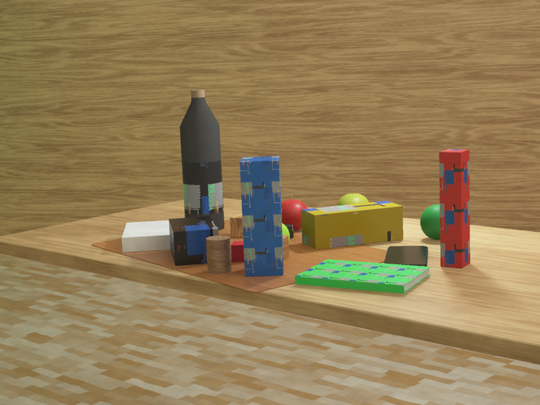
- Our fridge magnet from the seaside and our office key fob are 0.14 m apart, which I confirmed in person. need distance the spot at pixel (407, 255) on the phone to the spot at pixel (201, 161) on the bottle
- ~0.55 m
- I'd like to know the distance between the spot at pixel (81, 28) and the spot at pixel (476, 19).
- ~2.1 m
